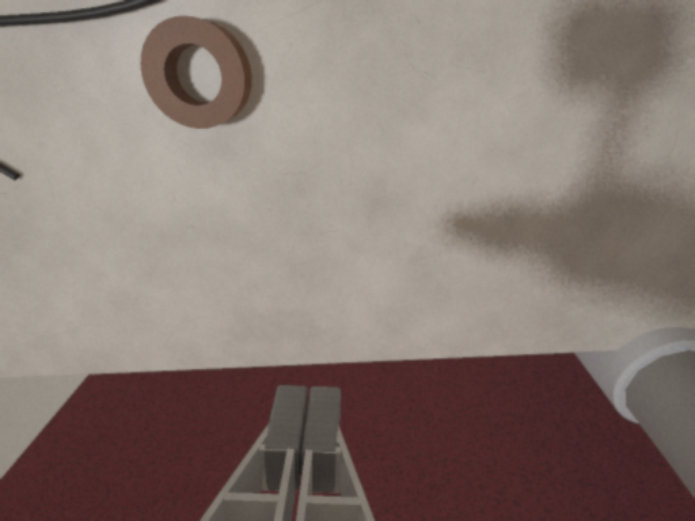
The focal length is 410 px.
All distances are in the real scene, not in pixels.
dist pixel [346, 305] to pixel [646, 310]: 233 mm
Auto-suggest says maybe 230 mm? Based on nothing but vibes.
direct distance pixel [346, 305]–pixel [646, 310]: 233 mm
